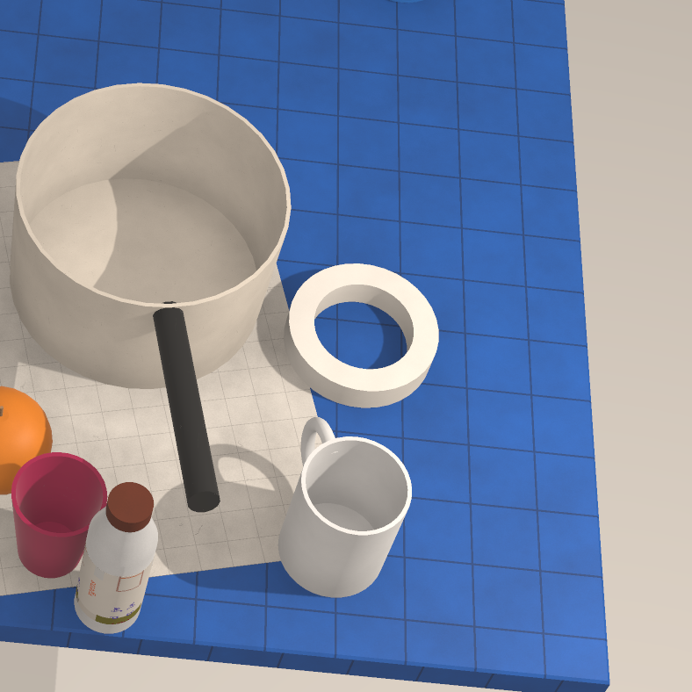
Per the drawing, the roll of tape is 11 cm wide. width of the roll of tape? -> 11 cm
